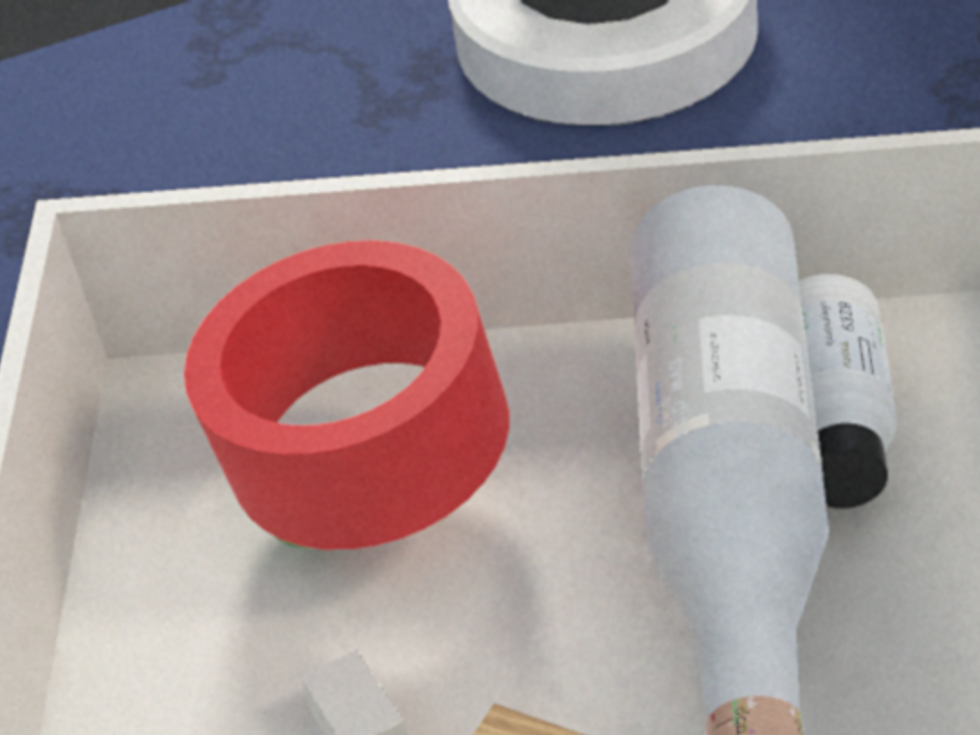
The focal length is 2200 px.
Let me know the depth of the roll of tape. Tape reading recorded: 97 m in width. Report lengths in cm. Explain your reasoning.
97 m can't be right, so I'll go by the picture.
Physical size ≈ 9.7 cm
Endpoints: (209, 442), (489, 349)
Apparent size = √((489 - 209)² + (442 - 349)²) = 295 px
Depth = focal length × physical size / apparent size = 2200 × 9.7 / 295 = 72.3 cm
